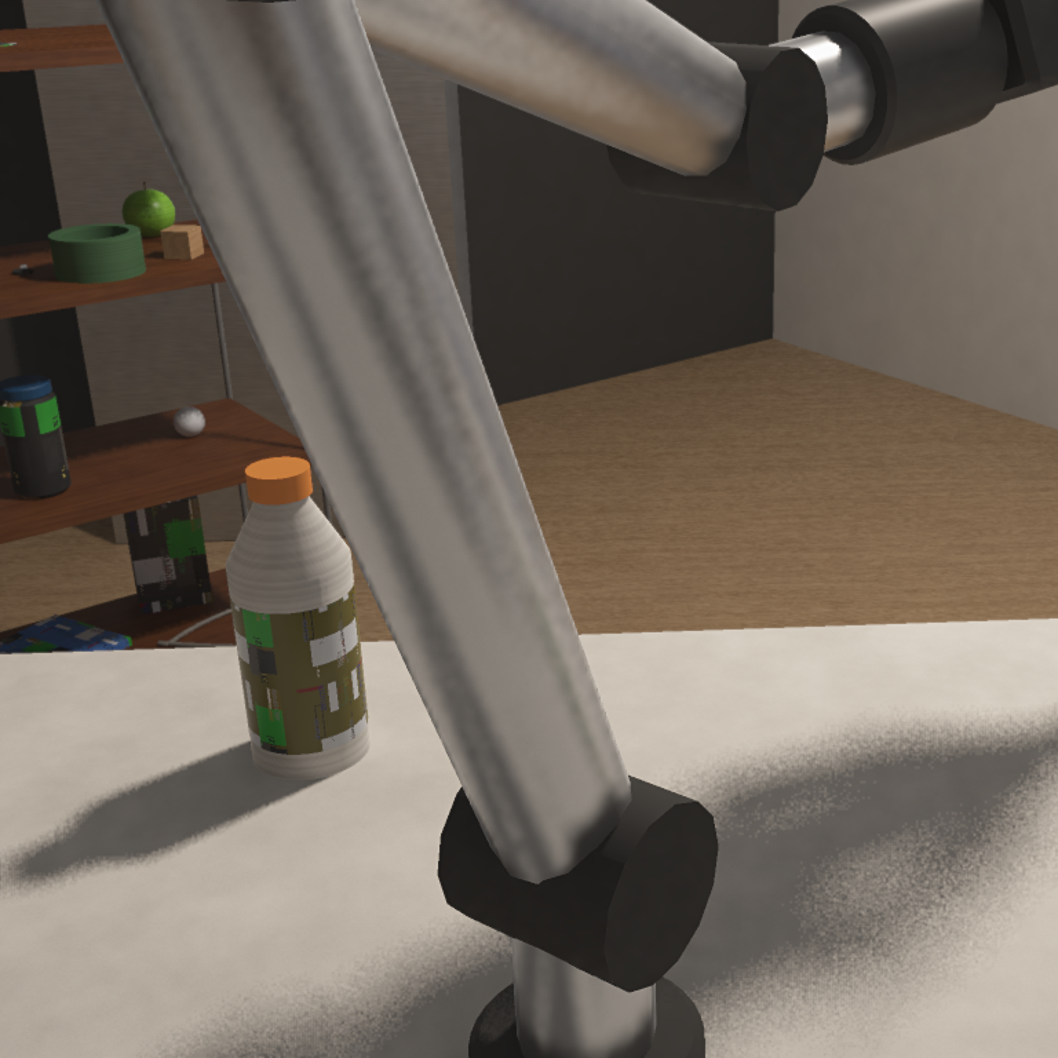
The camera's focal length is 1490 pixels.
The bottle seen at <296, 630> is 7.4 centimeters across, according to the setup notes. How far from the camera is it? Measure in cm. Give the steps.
Physical span ~ 7.4 cm, as given
Opposite edges: (234, 625), (356, 610)
Apparent span = sqrt((356 - 234)**2 + (625 - 610)**2) = 123 px
Depth = focal length * physical span / apparent span = 1490 * 7.4 / 123 = 89.6 cm
